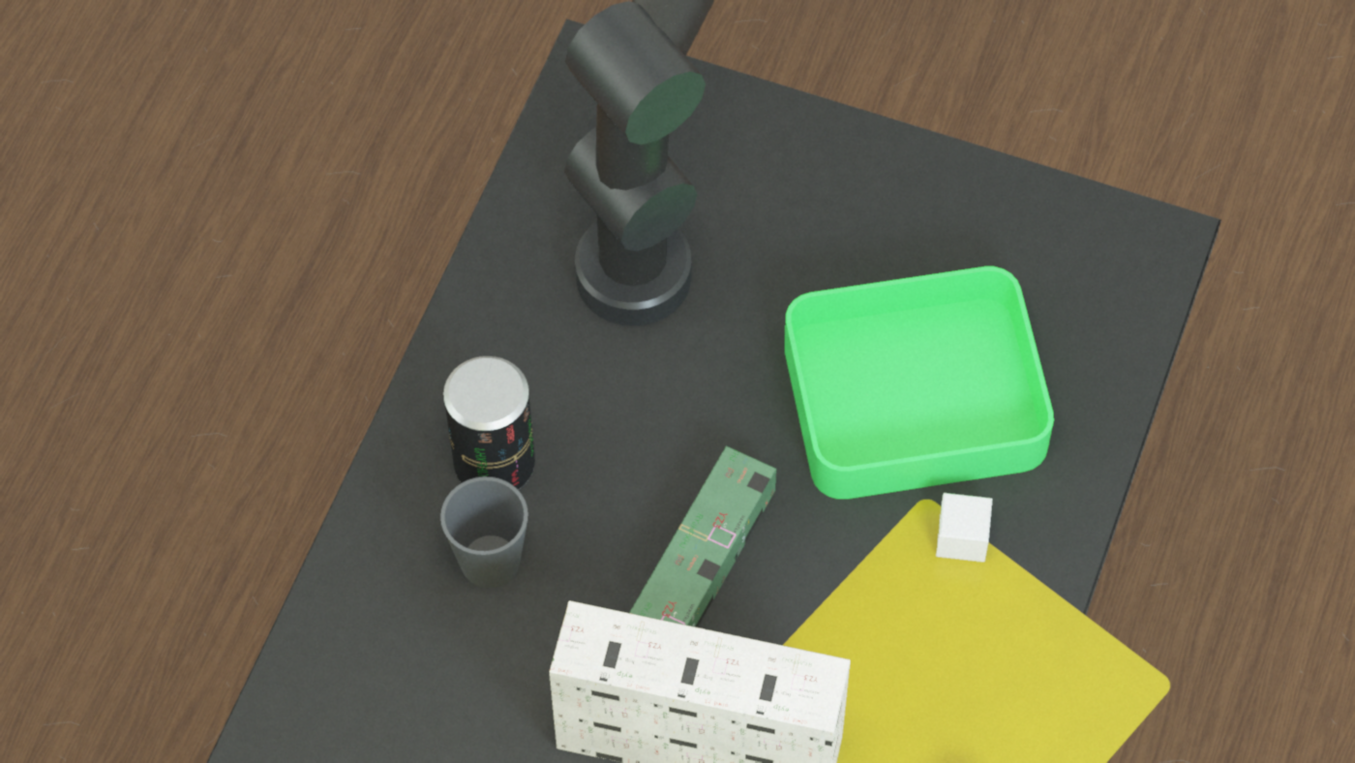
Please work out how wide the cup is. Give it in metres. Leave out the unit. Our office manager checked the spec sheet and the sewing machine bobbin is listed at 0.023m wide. 0.06
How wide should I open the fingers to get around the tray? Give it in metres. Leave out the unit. 0.2
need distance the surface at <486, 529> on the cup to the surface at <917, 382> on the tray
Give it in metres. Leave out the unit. 0.38
